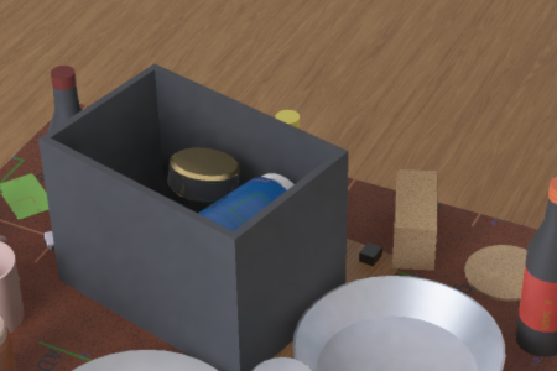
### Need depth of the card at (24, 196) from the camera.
1.97 meters

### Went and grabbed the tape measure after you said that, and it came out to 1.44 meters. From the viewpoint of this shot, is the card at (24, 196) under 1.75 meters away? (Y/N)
Y

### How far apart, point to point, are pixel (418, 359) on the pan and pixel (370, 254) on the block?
0.13 meters

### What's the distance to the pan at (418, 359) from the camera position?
1.25 meters

